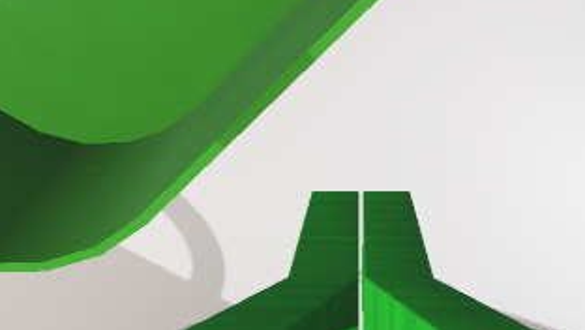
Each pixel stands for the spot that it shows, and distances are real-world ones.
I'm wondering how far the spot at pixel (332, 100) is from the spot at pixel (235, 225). 6.3 cm
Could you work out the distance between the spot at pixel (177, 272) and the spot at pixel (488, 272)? It's about 12.1 cm.
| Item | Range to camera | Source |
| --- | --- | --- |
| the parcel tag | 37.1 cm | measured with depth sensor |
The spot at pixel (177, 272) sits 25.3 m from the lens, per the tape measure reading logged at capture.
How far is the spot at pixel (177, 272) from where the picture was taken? About 25.3 cm, going by the photo. Is 25.3 m a typo?
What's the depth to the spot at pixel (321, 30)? Approximately 13.7 cm.
